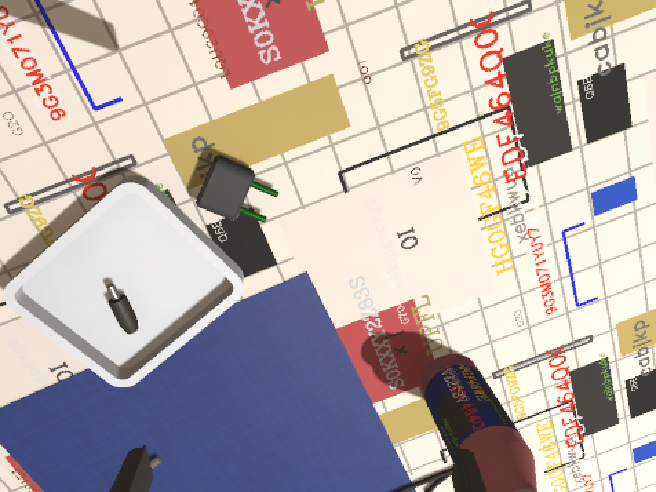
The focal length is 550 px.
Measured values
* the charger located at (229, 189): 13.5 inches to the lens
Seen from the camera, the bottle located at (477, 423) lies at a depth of 14.3 inches.
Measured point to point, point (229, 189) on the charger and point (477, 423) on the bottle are 8.7 inches apart.
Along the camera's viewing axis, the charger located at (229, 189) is 13.5 inches out.
